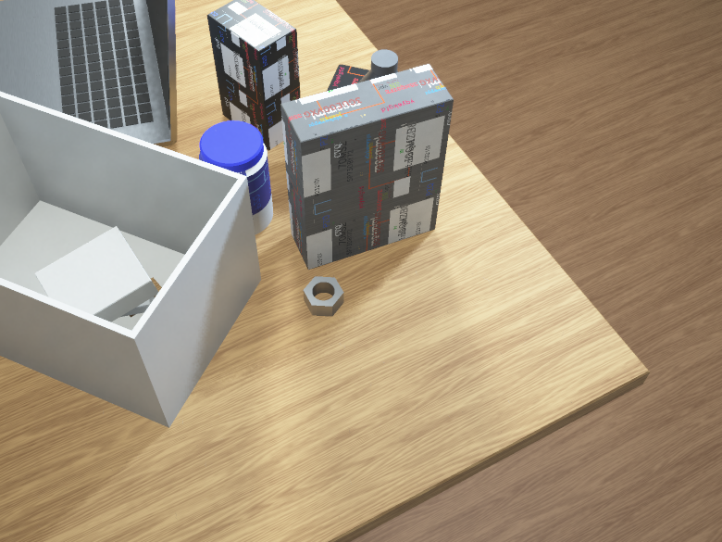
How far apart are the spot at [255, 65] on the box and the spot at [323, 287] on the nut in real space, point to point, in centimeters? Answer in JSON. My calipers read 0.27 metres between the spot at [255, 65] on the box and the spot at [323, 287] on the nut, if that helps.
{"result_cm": 27}
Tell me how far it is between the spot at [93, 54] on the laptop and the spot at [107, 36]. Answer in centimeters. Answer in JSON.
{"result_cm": 4}
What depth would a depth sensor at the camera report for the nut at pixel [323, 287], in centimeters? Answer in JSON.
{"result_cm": 93}
